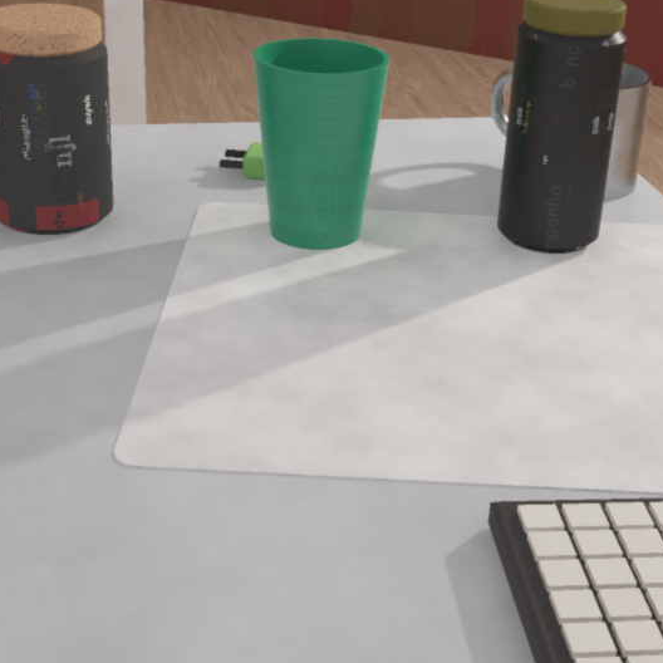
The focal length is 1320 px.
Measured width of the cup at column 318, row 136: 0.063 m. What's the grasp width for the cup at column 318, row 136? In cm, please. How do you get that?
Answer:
Actual span = 6.3 cm (as stated)
Answer: 6.3 cm
